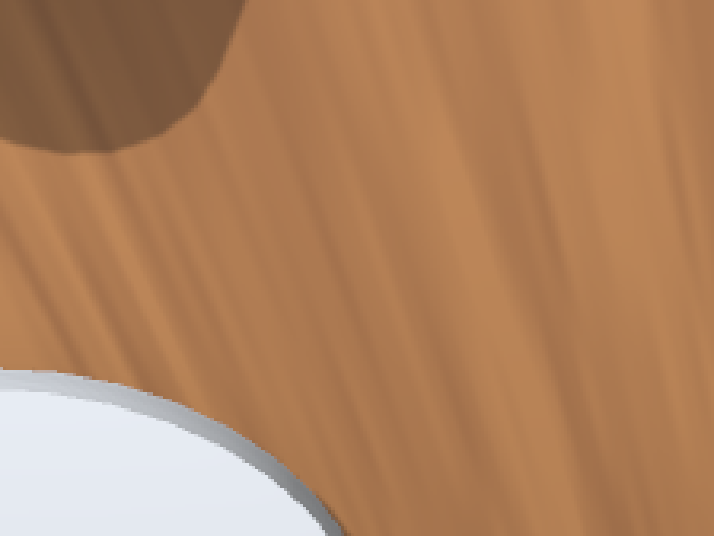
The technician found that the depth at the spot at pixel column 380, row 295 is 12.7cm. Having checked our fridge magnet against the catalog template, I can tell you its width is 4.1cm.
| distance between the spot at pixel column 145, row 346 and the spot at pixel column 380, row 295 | 2.4cm |
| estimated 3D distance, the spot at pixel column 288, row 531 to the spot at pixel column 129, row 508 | 1.7cm |
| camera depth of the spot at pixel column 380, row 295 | 12.7cm |
